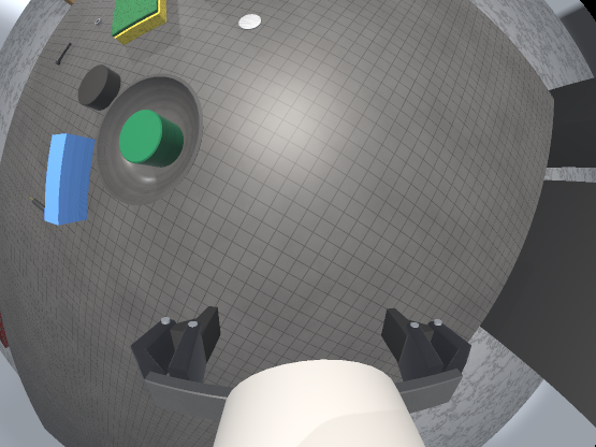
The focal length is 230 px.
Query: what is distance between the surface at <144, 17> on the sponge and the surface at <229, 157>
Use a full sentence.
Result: Going straight from the surface at <144, 17> on the sponge to the surface at <229, 157> covers 19 cm.
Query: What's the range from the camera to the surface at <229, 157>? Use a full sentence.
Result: The distance from the camera to the surface at <229, 157> is 18.2 cm.
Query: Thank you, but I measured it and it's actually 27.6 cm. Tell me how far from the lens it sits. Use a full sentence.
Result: The surface at <229, 157> has a depth from the camera of 27.6 cm.
